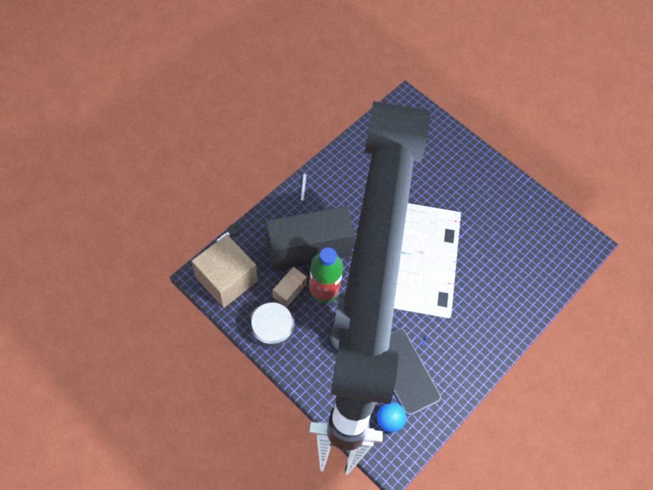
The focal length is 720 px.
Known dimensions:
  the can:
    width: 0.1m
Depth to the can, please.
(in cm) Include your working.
True size = 10.0 cm, as given
Edges: (249, 324), (294, 324)
Apparent size = 294 - 249 = 45 px
Distance from the camera = focal length * true size / apparent size = 720 * 10.0 / 45 = 160.0 cm
